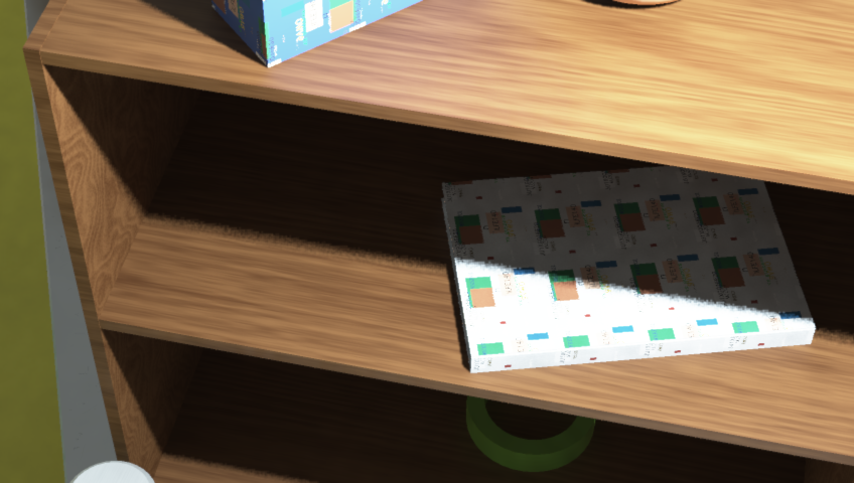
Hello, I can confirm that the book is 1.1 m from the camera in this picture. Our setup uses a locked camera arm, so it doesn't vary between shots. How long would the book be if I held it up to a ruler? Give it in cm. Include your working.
Distance from the camera ~ 110.0 cm, as given
Endpoints: (455, 278), (787, 249)
Size in pixels = sqrt((787 - 455)**2 + (278 - 249)**2) = 333 px
Focal length ~ 1610 px
True size = distance from the camera * size in pixels / focal length = 110.0 * 333 / 1610 = 22.8 cm
